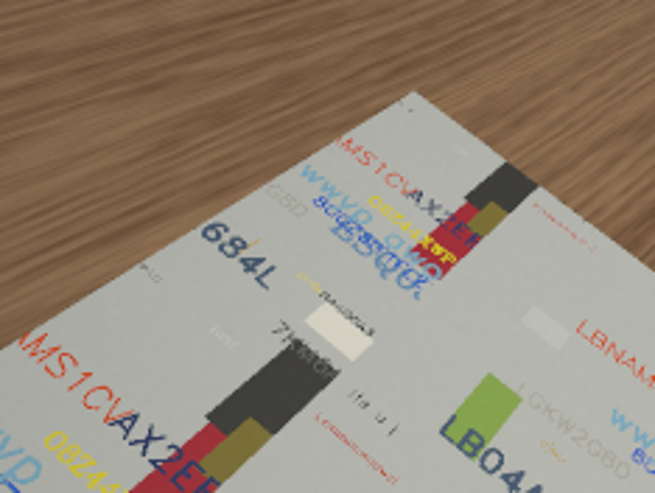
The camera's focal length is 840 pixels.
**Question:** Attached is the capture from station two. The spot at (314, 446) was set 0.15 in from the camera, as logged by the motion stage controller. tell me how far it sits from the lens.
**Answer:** About 7.3 in, going by the photo. Is 0.15 in a typo?

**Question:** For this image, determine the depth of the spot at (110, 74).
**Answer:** approx. 9.7 in

